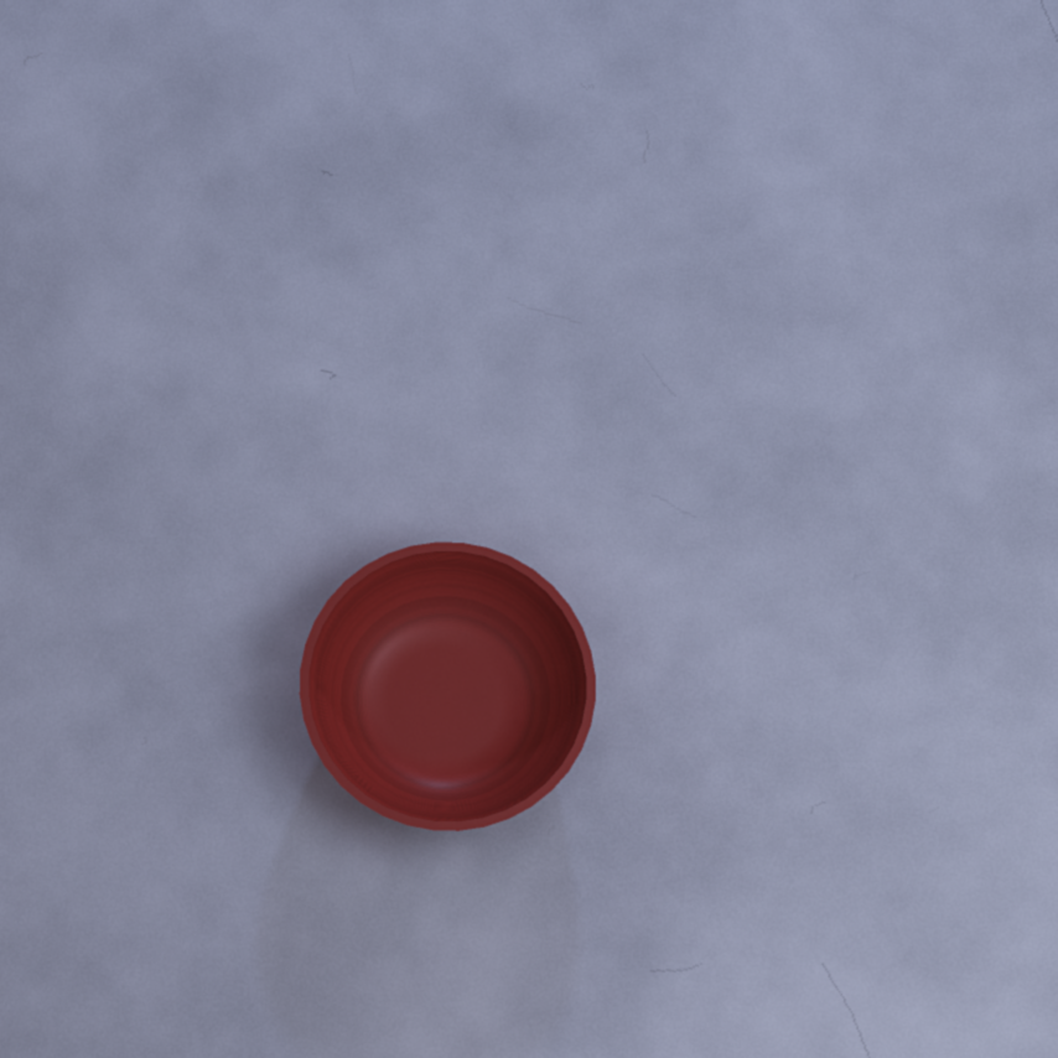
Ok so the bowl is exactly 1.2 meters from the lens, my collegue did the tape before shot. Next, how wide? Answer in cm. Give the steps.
Depth: about 120.0 cm (your figure)
Edges: (300, 686), (595, 686)
Apparent size = 595 - 300 = 295 px
Focal length: about 4410 px
True size = depth * apparent size / focal length = 120.0 * 295 / 4410 = 8.0 cm
